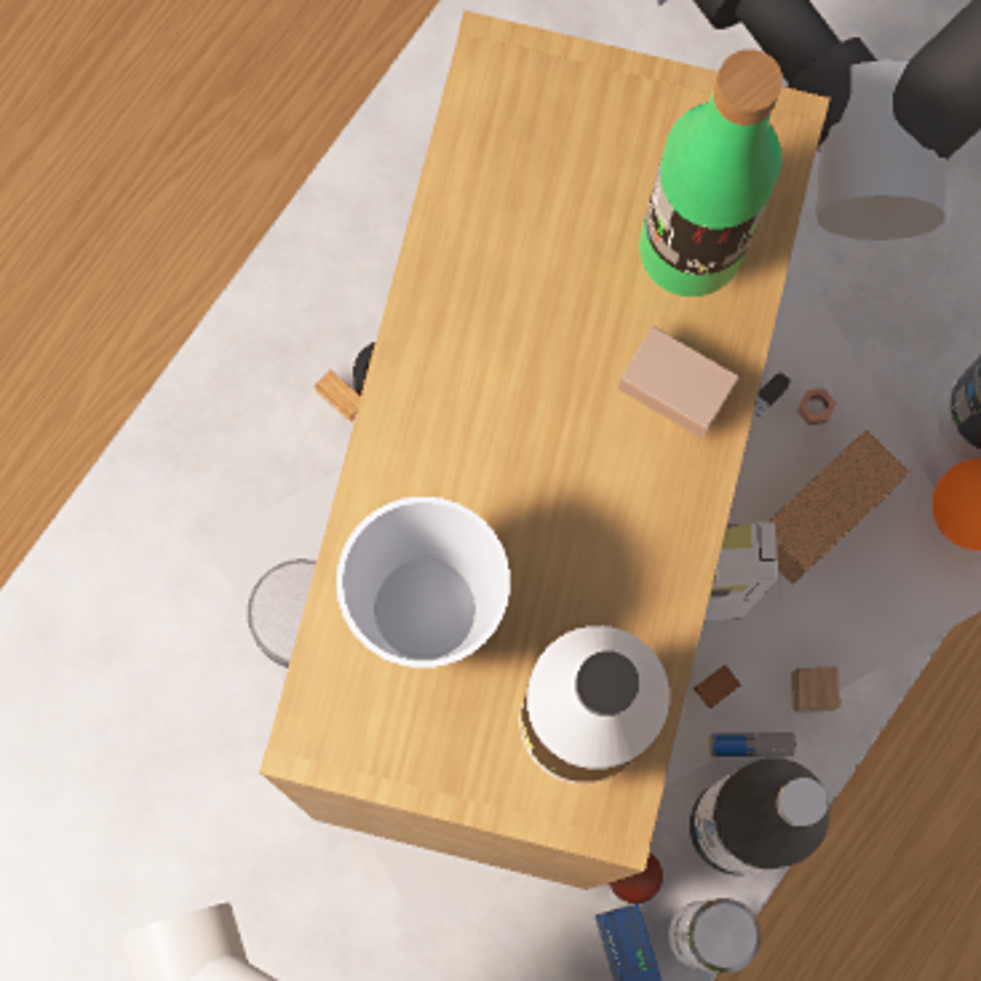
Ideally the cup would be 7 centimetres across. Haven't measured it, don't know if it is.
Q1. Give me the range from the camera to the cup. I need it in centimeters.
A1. 113.9cm, roughly.

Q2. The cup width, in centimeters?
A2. Approximately 8.9cm.

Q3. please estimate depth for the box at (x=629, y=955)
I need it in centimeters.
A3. The camera is 149.9cm from the box at (x=629, y=955).

